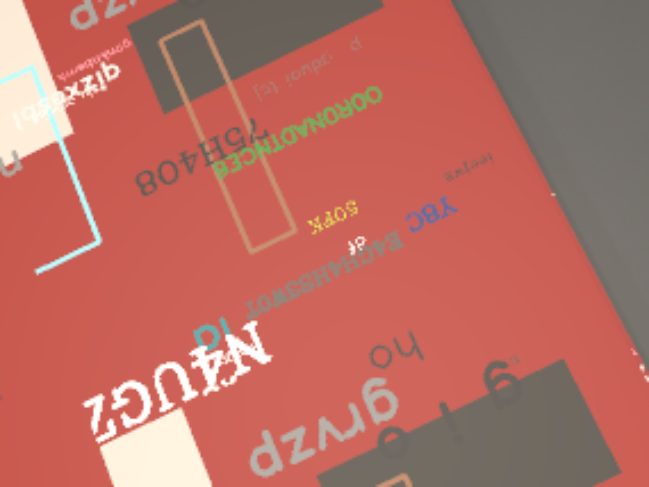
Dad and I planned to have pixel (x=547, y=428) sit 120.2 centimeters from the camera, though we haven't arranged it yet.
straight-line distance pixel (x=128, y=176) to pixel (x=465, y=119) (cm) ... 7
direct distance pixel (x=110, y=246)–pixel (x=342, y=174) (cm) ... 5
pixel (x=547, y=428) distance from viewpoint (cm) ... 29.9
